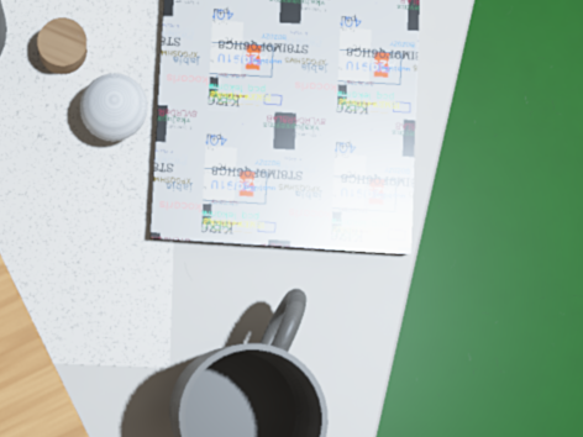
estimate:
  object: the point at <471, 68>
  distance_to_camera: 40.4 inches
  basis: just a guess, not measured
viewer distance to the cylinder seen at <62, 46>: 26.3 inches
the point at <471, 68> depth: 61.5 inches
